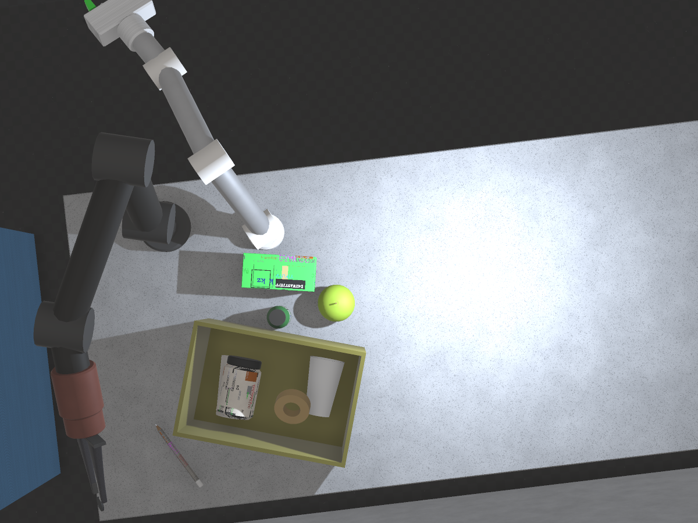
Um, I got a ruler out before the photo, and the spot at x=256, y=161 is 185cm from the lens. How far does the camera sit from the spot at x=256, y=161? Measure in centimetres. 185cm.
